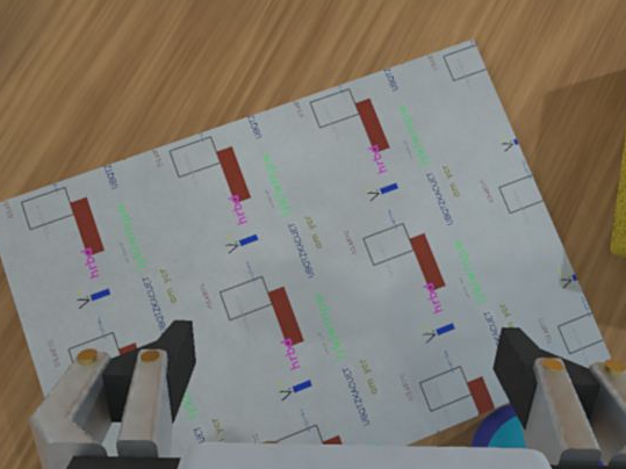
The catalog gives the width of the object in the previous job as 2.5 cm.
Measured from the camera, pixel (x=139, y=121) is 22 cm away.
